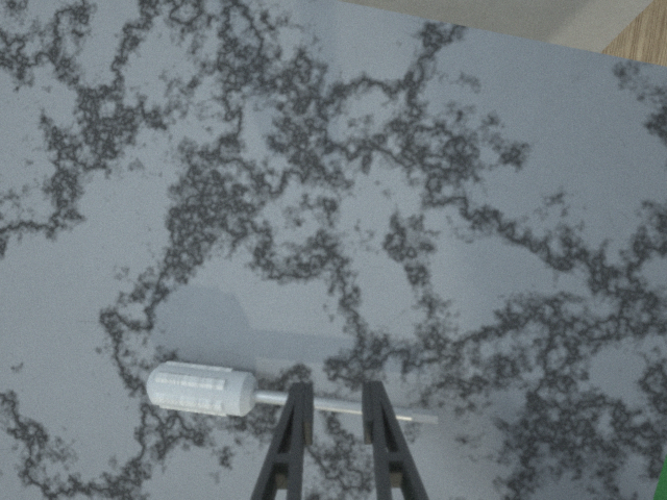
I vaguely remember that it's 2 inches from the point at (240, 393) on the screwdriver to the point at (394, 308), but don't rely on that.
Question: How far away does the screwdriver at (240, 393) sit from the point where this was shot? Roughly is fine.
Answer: The screwdriver at (240, 393) has a depth from the camera of 7 inches.

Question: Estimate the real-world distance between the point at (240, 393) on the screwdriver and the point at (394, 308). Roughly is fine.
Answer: The Euclidean distance from the point at (240, 393) on the screwdriver to the point at (394, 308) measures 3 inches.

